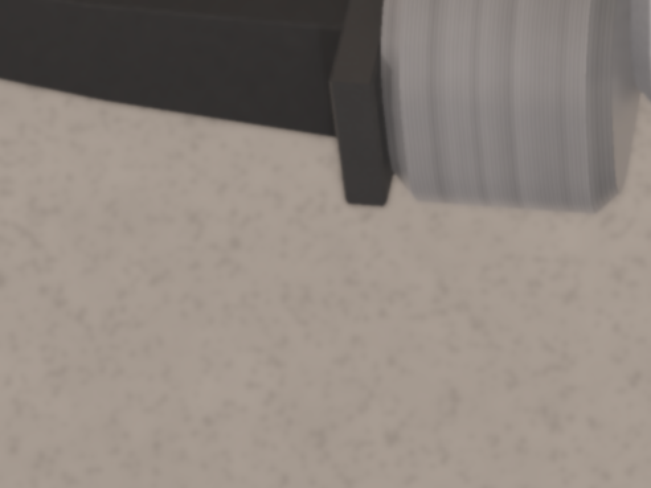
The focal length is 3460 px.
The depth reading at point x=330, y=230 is 190 cm.
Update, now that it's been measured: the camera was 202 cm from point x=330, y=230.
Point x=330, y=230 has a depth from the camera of 202 cm.
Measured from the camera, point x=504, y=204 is 50 cm away.
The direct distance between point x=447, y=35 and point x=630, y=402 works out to 148 cm.
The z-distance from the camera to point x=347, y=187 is 49 cm.
